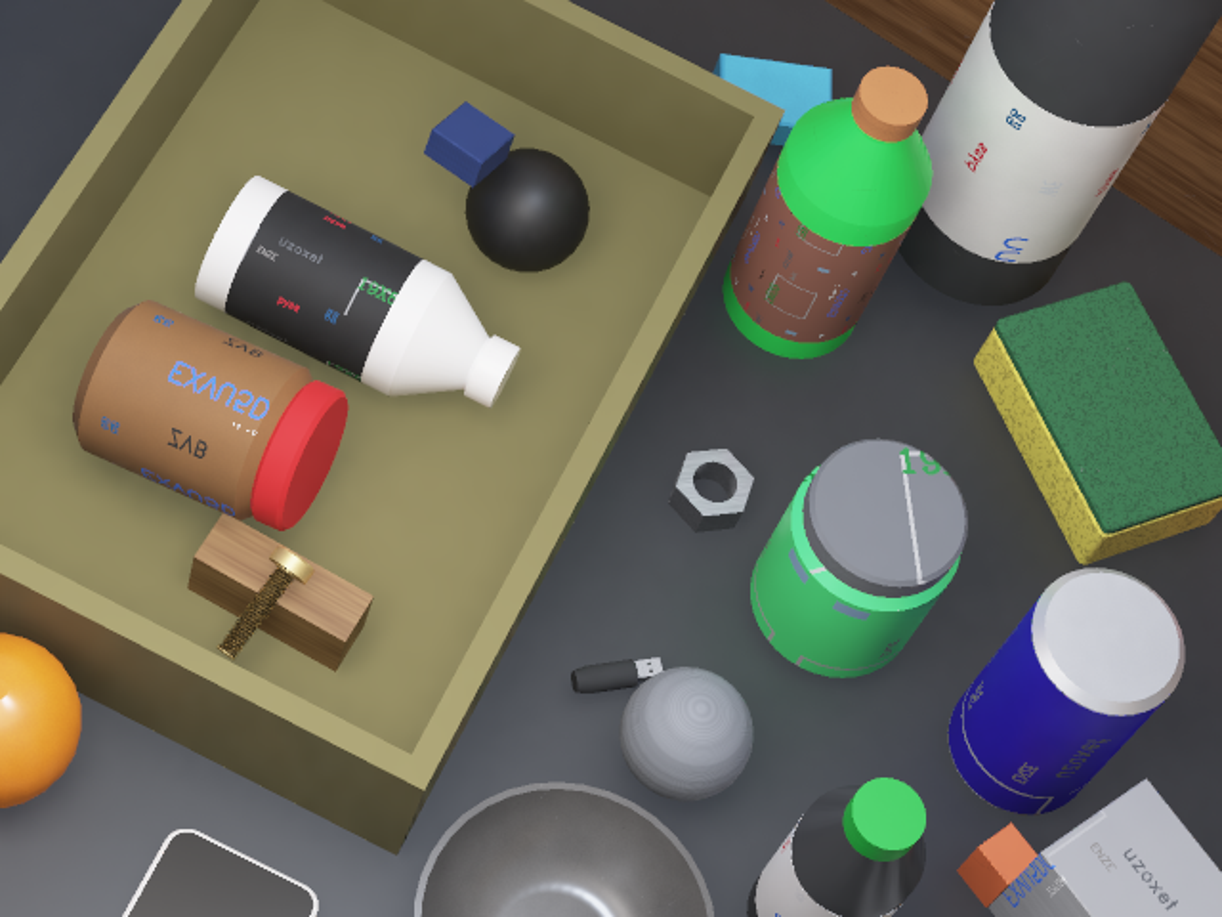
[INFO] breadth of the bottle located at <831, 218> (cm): 6
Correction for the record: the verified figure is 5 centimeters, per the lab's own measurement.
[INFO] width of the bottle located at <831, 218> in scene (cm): 5
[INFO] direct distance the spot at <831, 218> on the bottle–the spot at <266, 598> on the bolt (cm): 23
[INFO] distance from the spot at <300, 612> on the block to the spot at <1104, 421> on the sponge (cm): 30
